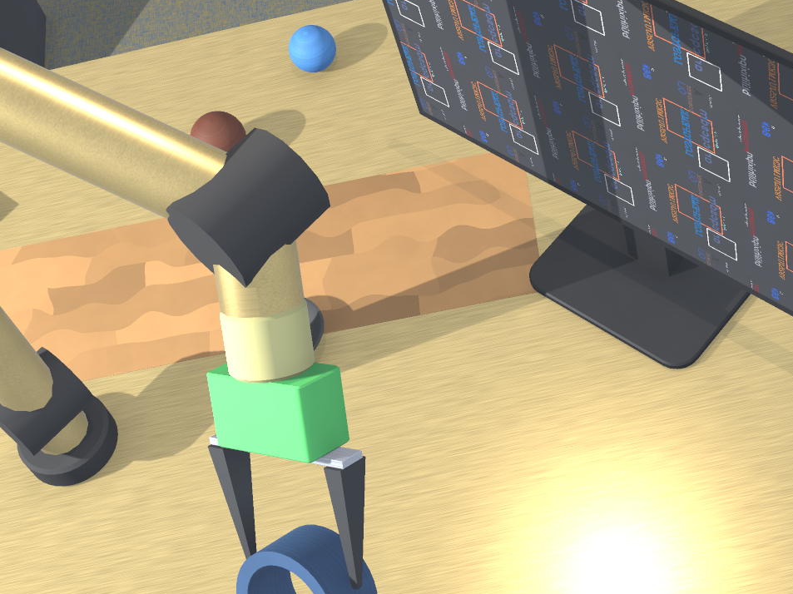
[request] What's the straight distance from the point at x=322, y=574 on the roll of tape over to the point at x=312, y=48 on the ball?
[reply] About 0.931 metres apart.
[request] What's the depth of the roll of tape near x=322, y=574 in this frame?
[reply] About 1.145 metres.
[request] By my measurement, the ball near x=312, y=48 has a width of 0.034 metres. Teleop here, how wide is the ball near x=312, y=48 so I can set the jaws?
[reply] 0.034 metres
